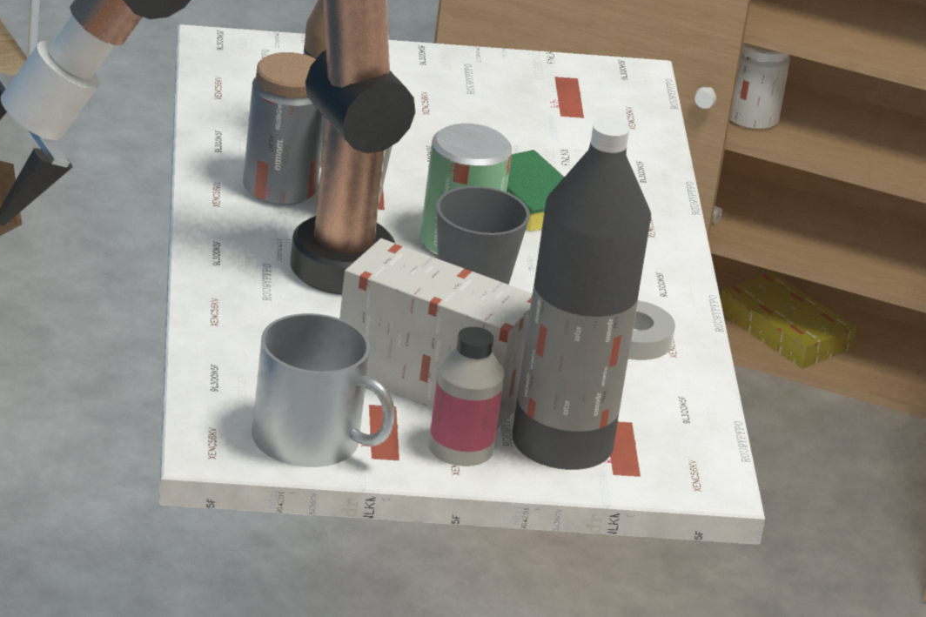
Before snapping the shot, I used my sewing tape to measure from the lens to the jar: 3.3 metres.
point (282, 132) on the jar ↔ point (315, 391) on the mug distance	0.4 metres
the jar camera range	3.3 metres
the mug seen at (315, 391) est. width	0.1 metres
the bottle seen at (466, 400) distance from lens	3 metres
